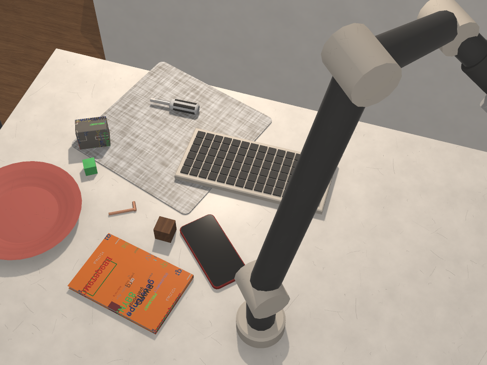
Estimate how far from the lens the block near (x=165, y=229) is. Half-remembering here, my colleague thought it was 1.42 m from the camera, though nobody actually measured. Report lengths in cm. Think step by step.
True span ≈ 4.0 cm
Edge pixels: (154, 226), (175, 232)
Span in pixels = √((175 - 154)² + (232 - 226)²) = 22 px
Focal length ≈ 730 px
Depth = focal length × true span / span in pixels = 730 × 4.0 / 22 = 132.7 cm
